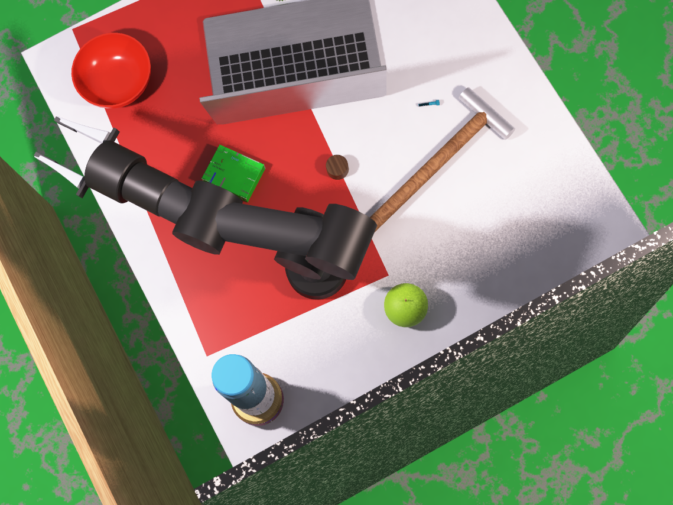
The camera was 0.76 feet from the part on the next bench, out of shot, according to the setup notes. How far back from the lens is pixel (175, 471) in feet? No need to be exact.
8
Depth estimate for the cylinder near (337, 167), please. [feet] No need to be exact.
7
